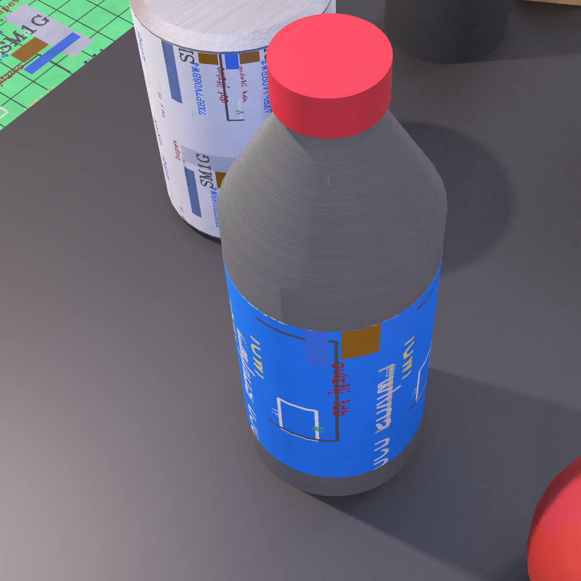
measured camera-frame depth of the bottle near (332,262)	26.7 cm
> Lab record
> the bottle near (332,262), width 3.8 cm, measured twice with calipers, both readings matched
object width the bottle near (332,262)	3.8 cm
